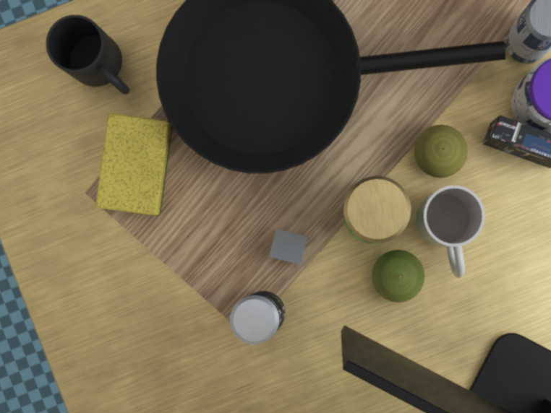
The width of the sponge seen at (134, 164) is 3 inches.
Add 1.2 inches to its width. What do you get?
4.2 inches.
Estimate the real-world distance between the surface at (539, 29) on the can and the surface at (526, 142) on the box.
~5.1 inches.
